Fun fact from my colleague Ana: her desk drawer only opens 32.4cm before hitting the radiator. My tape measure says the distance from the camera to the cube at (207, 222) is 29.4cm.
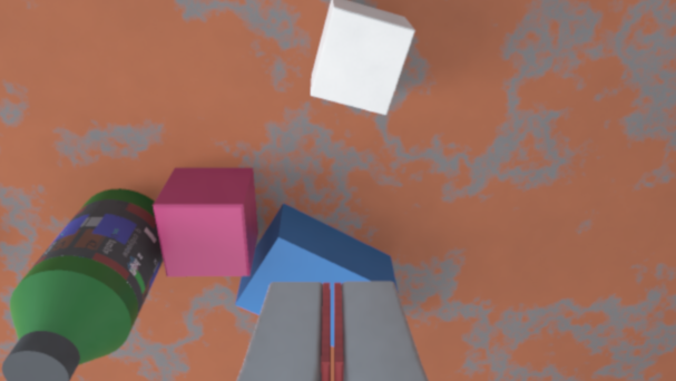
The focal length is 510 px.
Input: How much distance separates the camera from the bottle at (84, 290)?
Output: ~26cm
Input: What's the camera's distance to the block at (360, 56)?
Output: ~26.3cm
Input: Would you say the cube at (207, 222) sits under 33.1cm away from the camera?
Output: Yes
